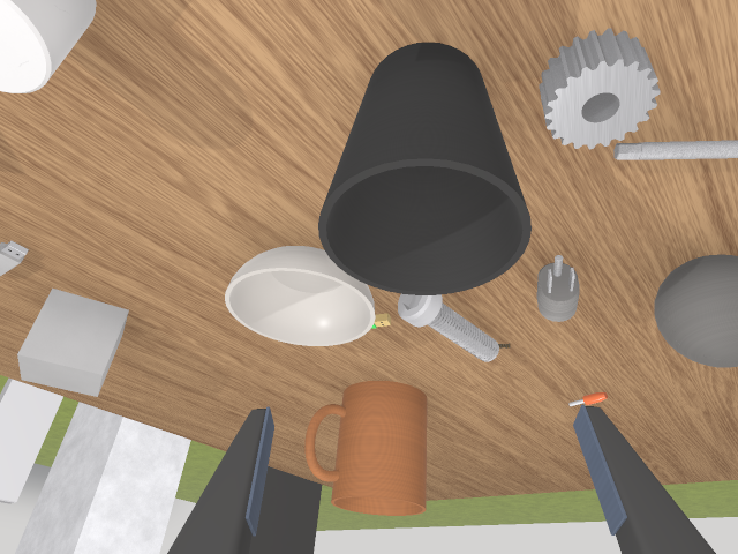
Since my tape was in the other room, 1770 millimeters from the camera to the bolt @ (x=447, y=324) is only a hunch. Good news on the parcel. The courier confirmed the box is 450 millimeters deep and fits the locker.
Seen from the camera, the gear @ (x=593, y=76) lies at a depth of 192 millimeters.
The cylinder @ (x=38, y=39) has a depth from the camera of 173 millimeters.
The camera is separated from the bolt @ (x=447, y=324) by 357 millimeters.
